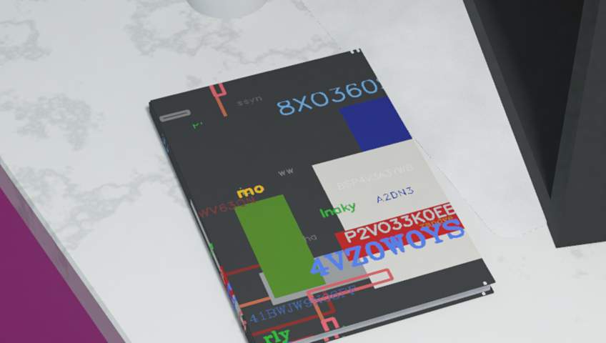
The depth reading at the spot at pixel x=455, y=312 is 79.9 cm.
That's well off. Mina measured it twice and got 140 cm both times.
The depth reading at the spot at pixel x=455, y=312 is 140 cm.
